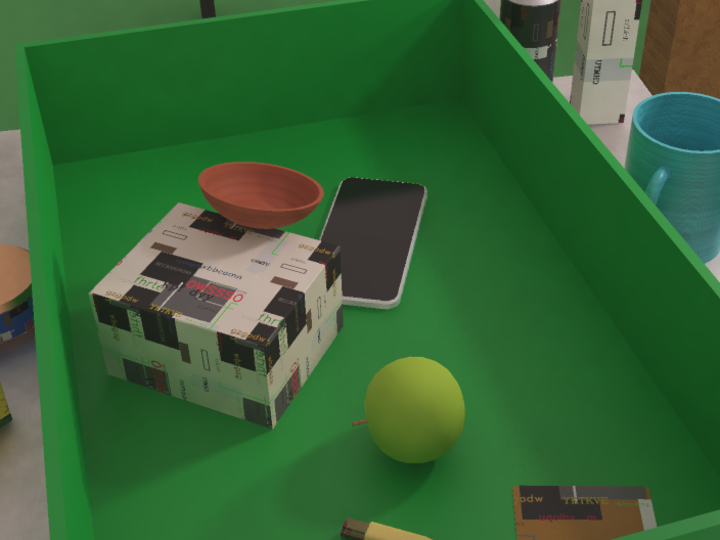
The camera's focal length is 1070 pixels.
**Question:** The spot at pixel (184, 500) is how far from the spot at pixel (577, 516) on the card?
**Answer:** Approx. 244 mm

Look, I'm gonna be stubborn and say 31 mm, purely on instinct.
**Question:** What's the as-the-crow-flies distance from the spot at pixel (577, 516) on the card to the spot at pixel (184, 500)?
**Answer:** Approx. 244 mm

